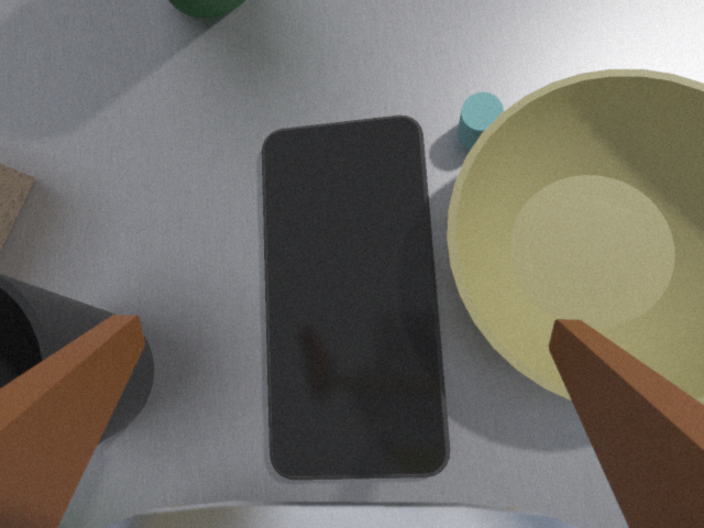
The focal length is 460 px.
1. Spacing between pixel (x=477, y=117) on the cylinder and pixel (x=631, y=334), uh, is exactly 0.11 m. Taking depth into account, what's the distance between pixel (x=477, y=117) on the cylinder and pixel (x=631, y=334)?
0.11 m
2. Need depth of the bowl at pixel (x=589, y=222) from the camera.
0.2 m
